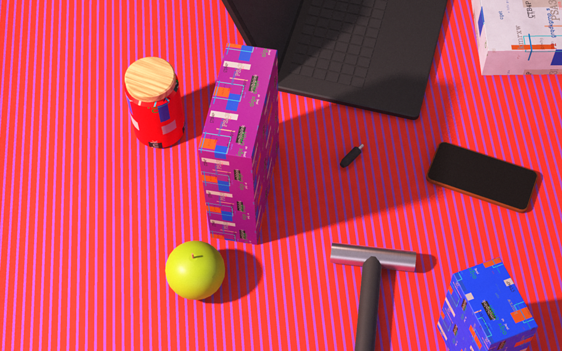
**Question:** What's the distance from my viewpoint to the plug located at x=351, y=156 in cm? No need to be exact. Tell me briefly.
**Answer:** Depth: 142 centimeters.

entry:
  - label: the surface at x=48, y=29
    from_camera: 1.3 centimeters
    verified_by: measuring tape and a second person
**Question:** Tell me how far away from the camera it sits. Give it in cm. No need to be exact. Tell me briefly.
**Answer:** About 156 centimeters, going by the photo. Is 1.3 centimeters a typo?

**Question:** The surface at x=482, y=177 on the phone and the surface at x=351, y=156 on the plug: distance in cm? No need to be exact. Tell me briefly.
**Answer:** It comes to 18 centimeters.

